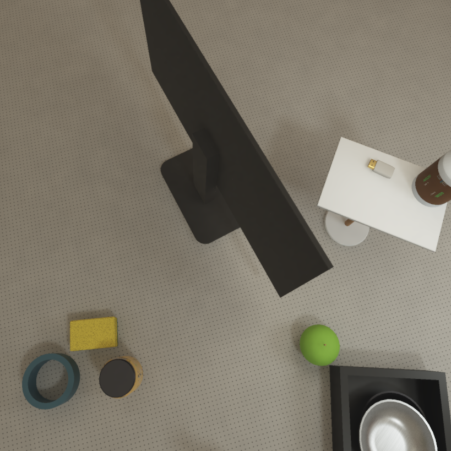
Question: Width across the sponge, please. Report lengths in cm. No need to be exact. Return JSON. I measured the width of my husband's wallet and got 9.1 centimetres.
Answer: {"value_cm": 6}

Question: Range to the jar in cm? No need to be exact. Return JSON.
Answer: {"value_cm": 83}

